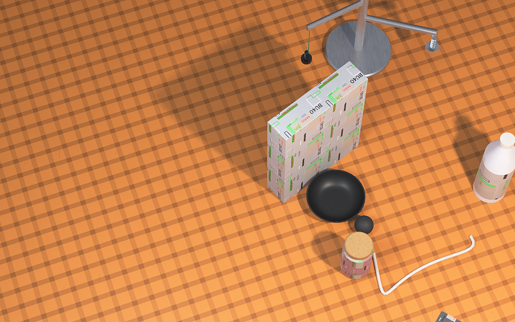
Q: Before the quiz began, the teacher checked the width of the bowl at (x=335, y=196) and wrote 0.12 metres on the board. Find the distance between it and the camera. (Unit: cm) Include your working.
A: Actual span = 12.0 cm (from the question)
Edge pixels: (306, 196), (365, 196)
Span in pixels = 365 − 306 = 59 px
Focal length ≈ 1200 px
Distance = focal length × actual span / span in pixels = 1200 × 12.0 / 59 = 244.1 cm
